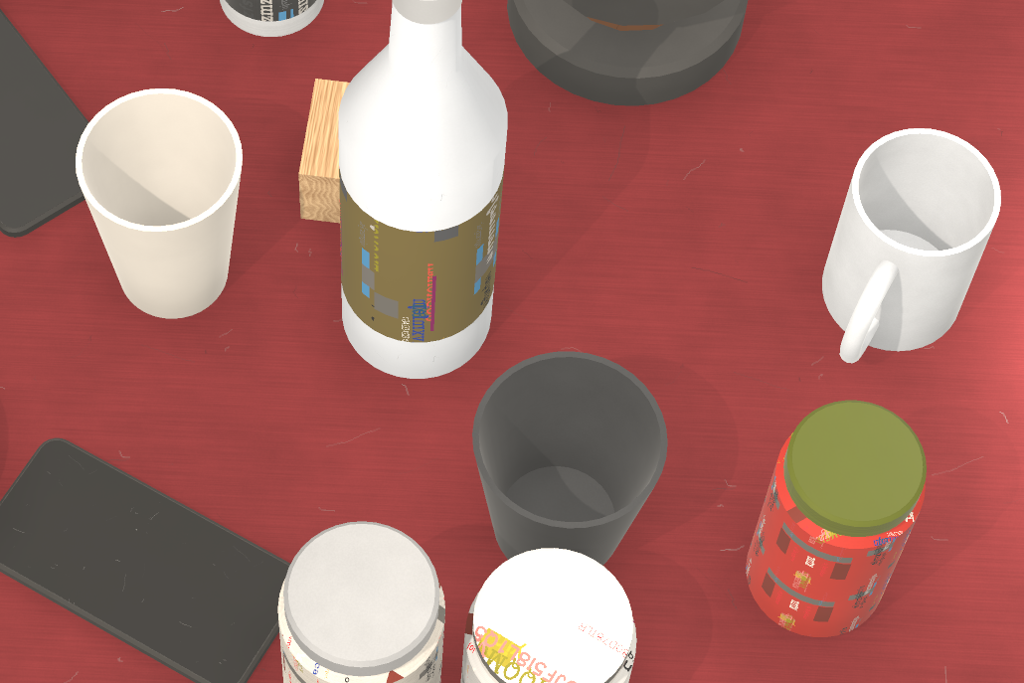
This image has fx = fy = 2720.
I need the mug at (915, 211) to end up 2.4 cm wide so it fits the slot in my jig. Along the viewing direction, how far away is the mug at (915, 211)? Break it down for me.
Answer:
Real span: about 6.9 cm
Endpoints: (836, 228), (975, 271)
Apparent span = sqrt((975 - 836)^2 + (271 - 228)^2) = 145 px
Depth = focal length * real span / apparent span = 2720 * 6.9 / 145 = 129.4 cm
